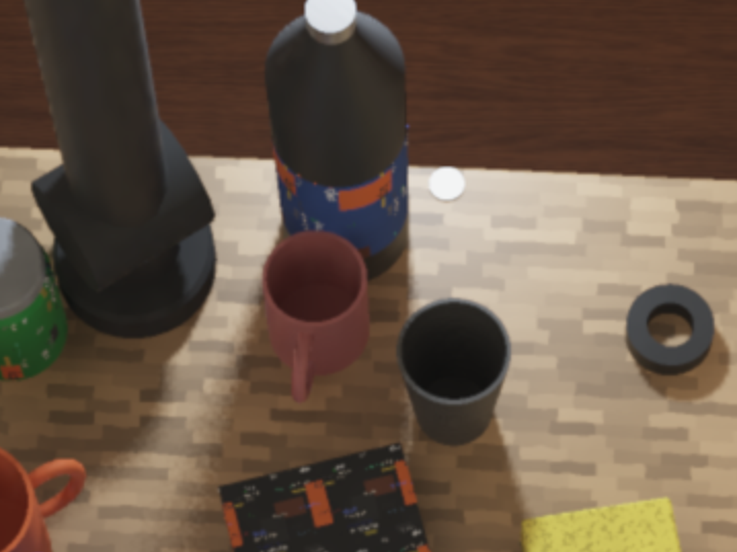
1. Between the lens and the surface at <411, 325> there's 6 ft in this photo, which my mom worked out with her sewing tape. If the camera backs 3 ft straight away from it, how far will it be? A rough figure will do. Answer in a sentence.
That comes to 9 ft.
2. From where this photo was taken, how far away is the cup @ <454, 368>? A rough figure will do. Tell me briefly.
6 ft.
